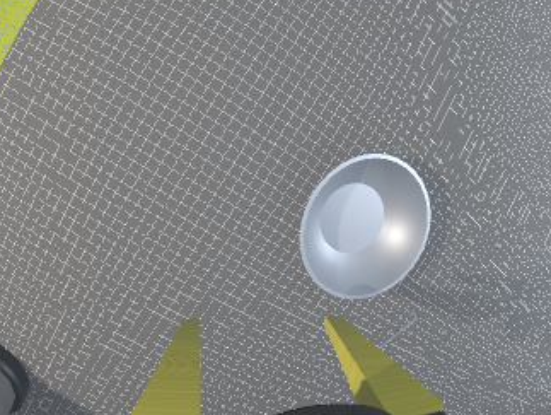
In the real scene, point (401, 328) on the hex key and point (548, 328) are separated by 302 millimetres, point to point.
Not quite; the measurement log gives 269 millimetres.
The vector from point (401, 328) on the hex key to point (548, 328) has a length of 269 millimetres.
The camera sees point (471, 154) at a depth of 278 millimetres.
